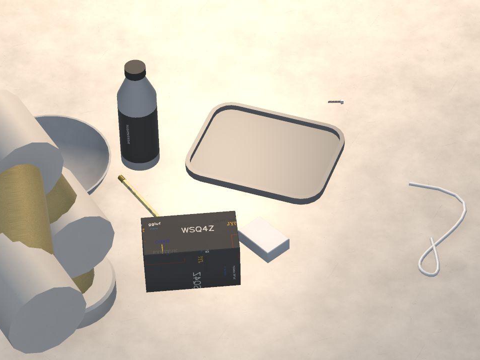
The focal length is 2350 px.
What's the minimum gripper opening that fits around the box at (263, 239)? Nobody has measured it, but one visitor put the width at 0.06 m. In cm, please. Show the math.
Depth ≈ 327.8 cm
Opposite edges: (253, 252), (273, 227)
Apparent size = √((273 - 253)² + (252 - 227)²) = 32 px
Actual size = depth × apparent size / focal length = 327.8 × 32 / 2350 = 4.5 cm
